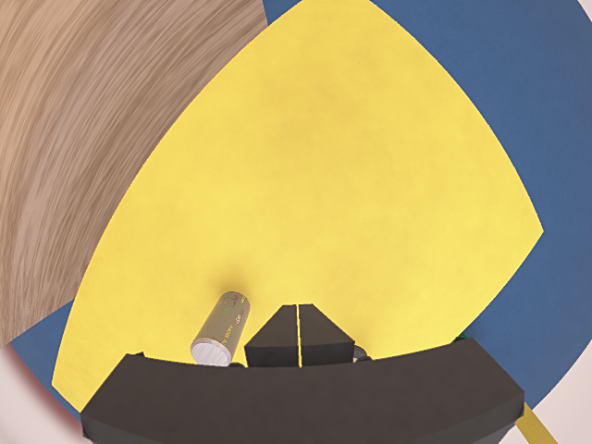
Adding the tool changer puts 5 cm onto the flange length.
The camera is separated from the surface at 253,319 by 39 cm.
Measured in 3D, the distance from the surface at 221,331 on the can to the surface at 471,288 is 42 cm.
